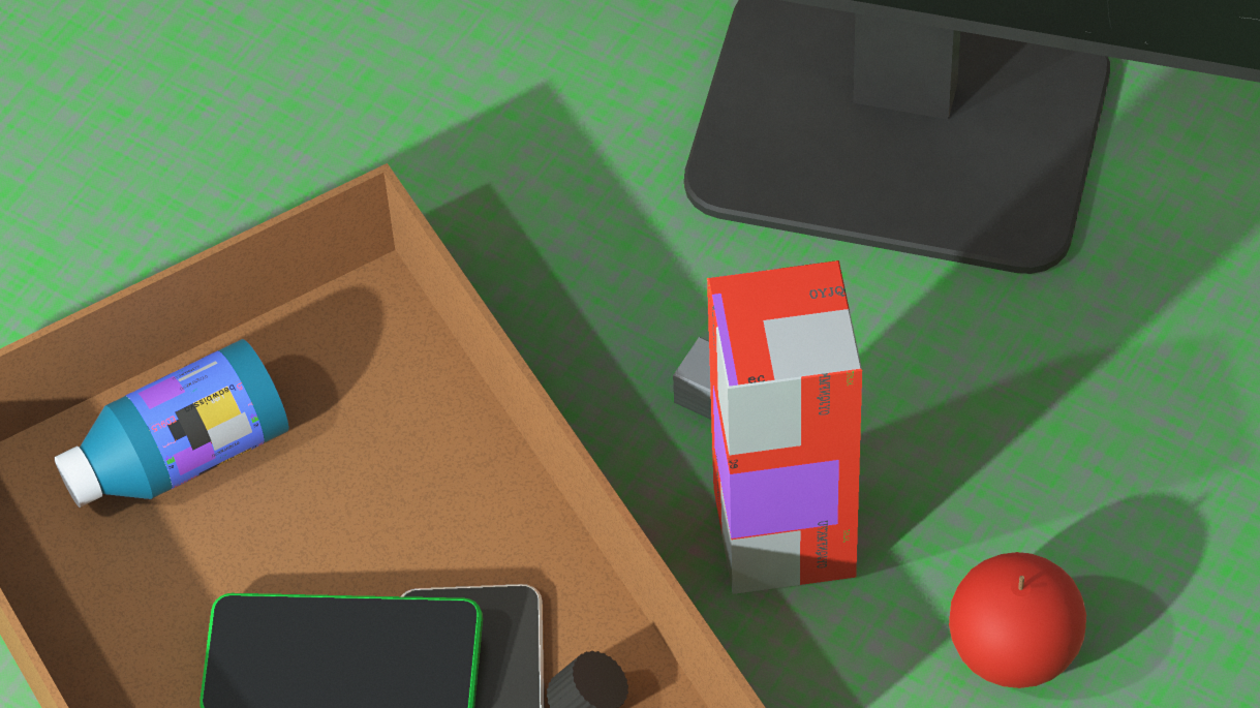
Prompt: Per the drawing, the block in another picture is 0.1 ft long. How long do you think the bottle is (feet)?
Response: 0.4 ft

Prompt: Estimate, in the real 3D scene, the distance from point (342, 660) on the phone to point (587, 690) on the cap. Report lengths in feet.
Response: 0.4 ft

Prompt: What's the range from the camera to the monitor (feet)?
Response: 6.9 ft

